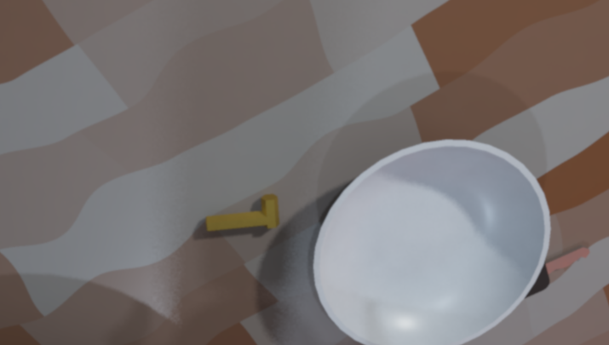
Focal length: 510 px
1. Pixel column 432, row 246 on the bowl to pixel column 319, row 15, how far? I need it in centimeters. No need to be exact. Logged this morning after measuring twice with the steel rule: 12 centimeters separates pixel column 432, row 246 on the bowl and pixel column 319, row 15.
12 centimeters
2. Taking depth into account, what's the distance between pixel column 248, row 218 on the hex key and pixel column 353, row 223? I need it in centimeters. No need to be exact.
5 centimeters
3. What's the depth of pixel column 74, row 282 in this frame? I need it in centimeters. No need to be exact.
23 centimeters
